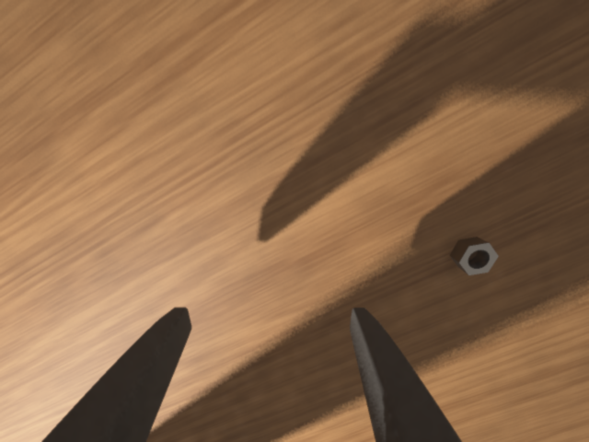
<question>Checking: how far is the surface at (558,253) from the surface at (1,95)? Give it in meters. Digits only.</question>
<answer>0.33</answer>
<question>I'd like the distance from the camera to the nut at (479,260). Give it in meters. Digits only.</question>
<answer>0.15</answer>
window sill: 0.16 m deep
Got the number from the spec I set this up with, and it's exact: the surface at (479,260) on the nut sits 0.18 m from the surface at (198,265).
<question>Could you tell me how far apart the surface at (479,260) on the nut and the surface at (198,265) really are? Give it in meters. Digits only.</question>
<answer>0.18</answer>
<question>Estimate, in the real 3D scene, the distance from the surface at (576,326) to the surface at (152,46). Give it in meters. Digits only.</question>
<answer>0.32</answer>
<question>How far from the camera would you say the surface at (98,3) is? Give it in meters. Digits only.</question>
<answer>0.12</answer>
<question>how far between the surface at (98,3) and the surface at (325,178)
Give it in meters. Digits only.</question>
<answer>0.14</answer>
